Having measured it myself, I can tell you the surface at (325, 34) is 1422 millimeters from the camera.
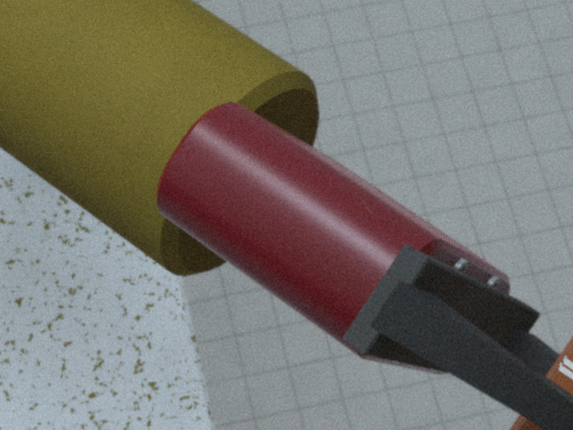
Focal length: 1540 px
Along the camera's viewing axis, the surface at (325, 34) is 1422 millimeters out.
